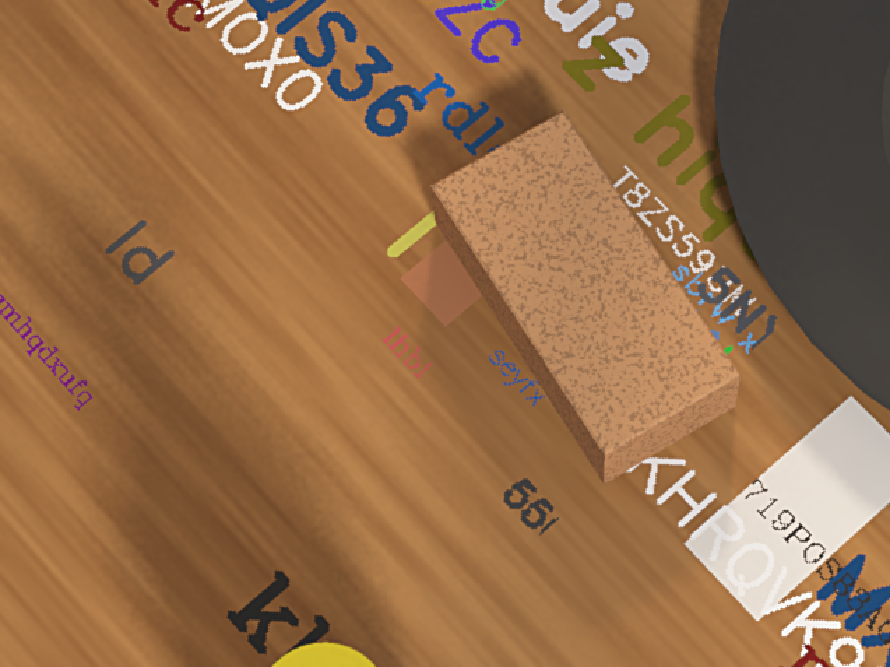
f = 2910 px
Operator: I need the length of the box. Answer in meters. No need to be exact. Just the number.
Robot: 0.11
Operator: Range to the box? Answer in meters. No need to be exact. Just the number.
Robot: 0.89
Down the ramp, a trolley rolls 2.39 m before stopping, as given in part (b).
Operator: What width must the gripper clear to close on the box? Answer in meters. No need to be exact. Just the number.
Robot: 0.05
